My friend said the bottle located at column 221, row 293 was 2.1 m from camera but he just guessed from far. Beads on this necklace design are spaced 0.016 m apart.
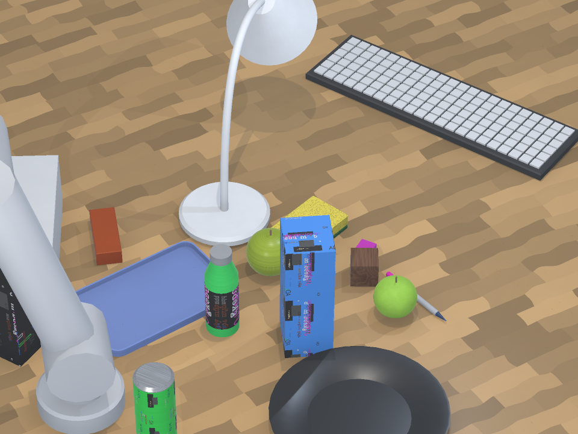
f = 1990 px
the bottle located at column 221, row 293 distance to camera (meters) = 2.71
